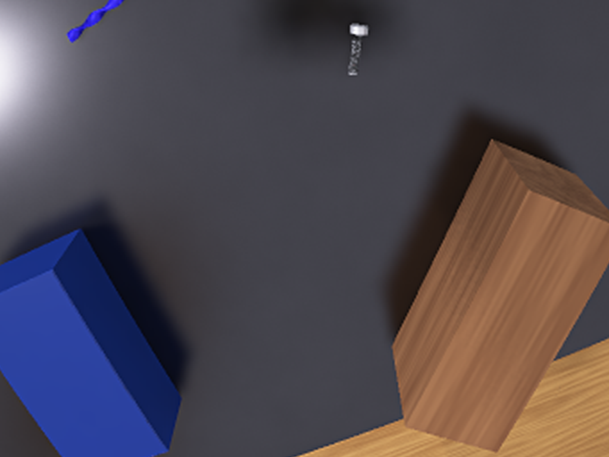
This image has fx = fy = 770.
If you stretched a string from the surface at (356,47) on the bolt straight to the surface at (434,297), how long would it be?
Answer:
approximately 11.5cm
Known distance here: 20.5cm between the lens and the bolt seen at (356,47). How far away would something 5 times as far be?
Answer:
102.5cm
